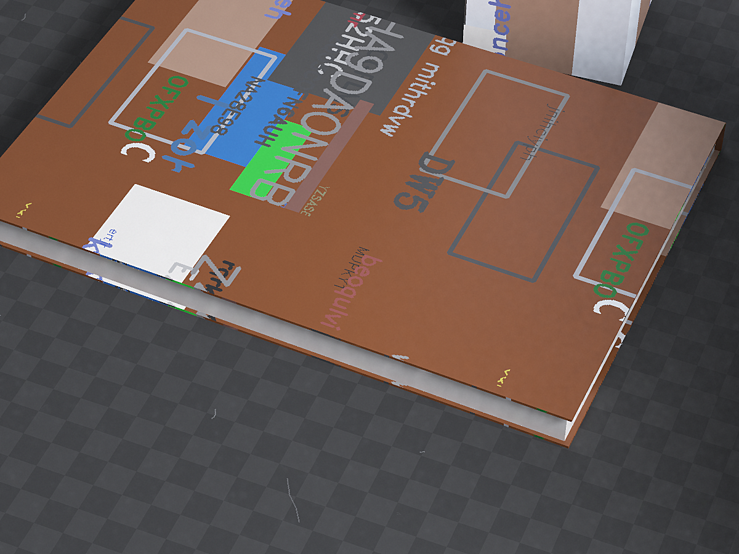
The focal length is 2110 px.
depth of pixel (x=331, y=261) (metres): 0.706
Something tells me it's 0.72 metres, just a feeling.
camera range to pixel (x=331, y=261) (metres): 0.706
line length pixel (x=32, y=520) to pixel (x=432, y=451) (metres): 0.127
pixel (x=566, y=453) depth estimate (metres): 0.668
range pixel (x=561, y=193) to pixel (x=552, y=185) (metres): 0.005
